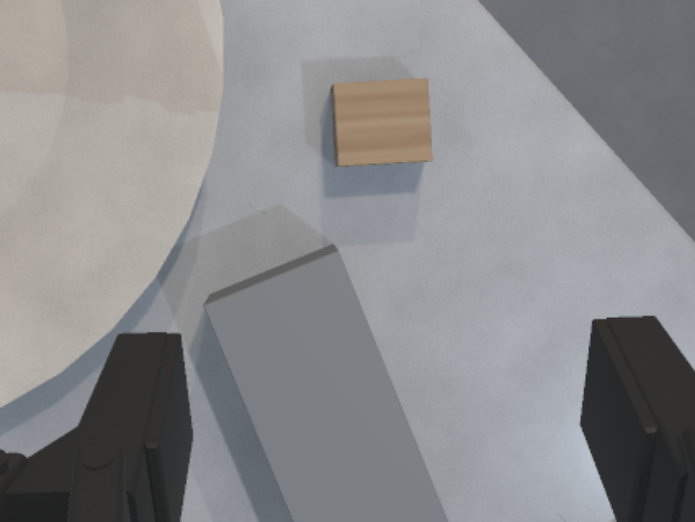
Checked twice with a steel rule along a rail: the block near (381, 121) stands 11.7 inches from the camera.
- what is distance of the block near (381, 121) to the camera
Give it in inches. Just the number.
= 11.7
